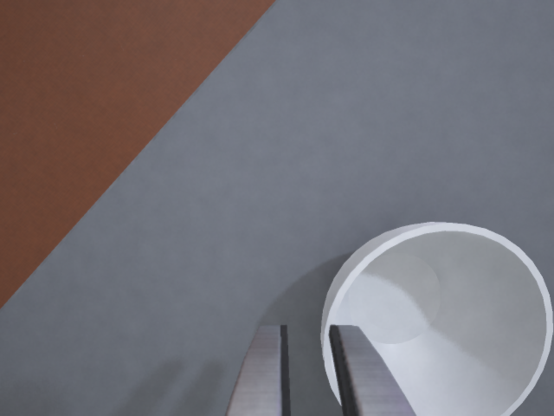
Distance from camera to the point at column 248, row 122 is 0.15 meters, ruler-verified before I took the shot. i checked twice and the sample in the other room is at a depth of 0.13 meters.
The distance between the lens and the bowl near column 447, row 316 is 0.162 meters.
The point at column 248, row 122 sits 0.15 meters from the camera.
